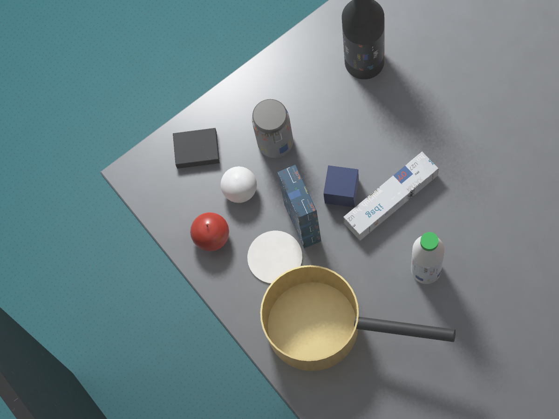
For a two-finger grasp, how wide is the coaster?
About 0.1 metres.
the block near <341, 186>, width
Around 0.06 metres, I'd say.
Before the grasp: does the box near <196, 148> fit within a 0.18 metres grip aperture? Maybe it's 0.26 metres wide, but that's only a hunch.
yes
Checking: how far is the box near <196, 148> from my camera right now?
Roughly 2.46 metres.
